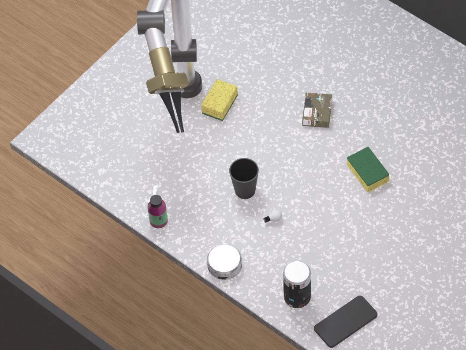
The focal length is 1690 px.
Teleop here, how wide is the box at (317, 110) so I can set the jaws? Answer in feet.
about 0.2 feet
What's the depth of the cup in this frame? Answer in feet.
about 14 feet
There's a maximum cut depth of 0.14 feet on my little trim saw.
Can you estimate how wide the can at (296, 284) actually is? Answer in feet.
about 0.2 feet
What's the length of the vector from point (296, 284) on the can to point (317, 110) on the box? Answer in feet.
about 1.9 feet
